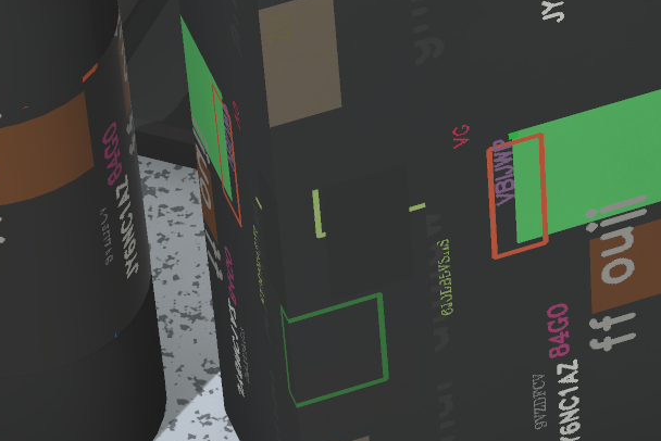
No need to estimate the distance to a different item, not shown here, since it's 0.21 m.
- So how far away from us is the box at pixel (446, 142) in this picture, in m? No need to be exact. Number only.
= 0.94
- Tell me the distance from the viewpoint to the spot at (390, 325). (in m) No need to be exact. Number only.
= 0.97
